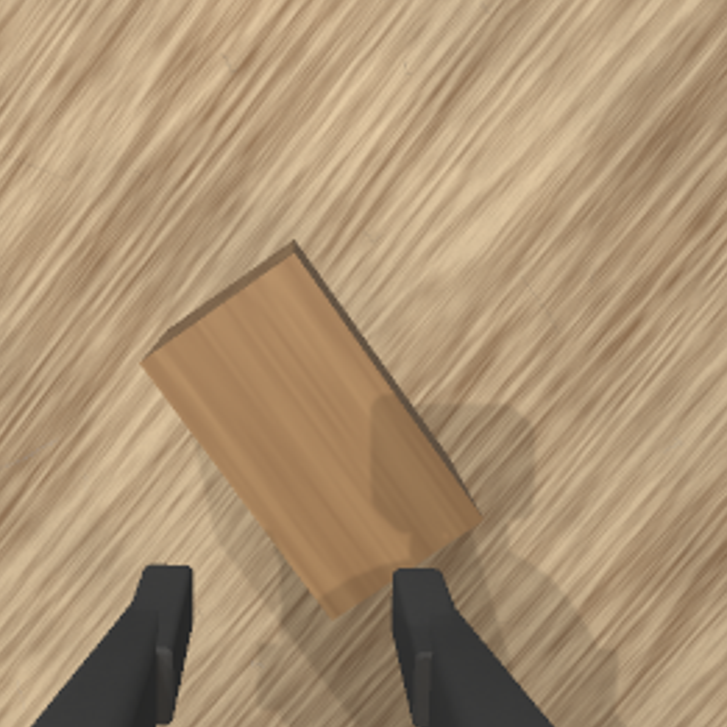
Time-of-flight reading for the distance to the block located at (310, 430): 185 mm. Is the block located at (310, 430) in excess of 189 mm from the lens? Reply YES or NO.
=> NO
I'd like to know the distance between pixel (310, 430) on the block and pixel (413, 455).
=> 22 mm
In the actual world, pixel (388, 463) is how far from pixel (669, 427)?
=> 88 mm
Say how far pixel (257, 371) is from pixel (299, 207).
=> I get 54 mm.
